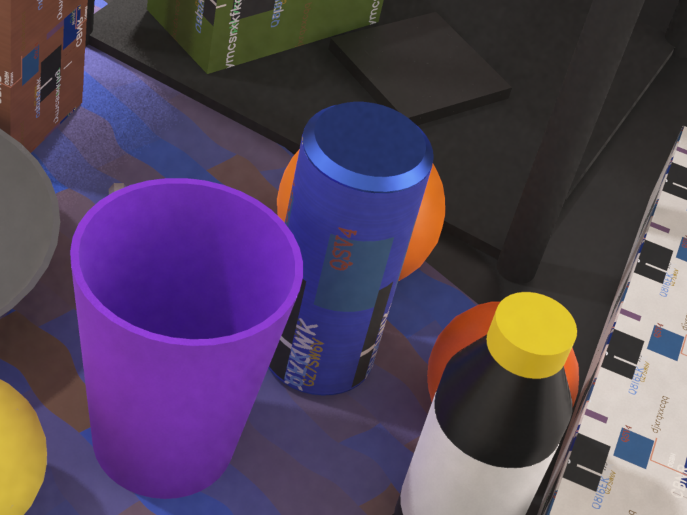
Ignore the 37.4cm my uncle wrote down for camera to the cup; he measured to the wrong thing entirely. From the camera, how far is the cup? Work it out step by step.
True span ≈ 7.9 cm
Edge pixels: (81, 348), (285, 324)
Span in the image = √((285 - 81)² + (348 - 324)²) = 205 px
Focal length ≈ 1360 px
Depth = focal length × true span / span in the image = 1360 × 7.9 / 205 = 52.4 cm
